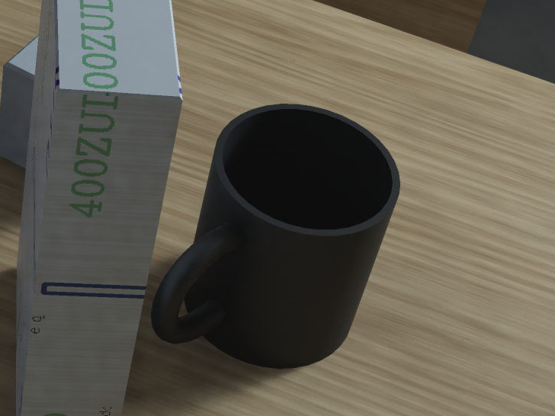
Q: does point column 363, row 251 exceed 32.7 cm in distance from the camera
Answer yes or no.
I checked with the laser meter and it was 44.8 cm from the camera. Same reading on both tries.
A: Yes
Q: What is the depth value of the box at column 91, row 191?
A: About 35.1 cm
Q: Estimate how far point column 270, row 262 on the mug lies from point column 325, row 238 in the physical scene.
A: About 2.1 cm
